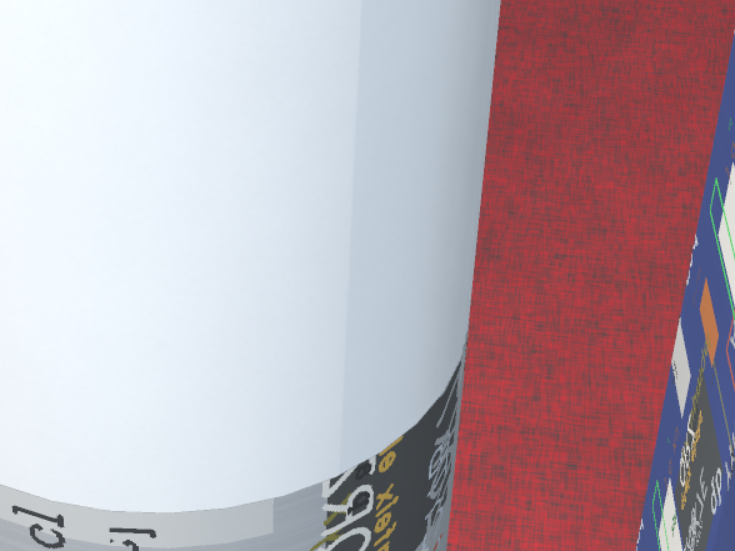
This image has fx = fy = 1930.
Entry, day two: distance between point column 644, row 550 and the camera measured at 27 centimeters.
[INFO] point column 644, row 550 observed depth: 27 centimeters
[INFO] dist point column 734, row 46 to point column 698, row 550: 6 centimeters
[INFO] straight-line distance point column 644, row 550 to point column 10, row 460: 9.8 centimeters
